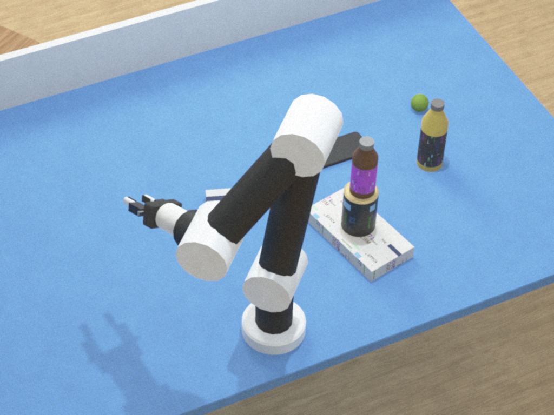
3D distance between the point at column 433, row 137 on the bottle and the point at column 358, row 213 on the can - 0.29 m
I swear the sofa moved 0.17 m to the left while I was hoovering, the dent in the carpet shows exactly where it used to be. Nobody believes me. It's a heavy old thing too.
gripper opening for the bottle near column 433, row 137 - 0.06 m
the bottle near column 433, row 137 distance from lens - 3.18 m
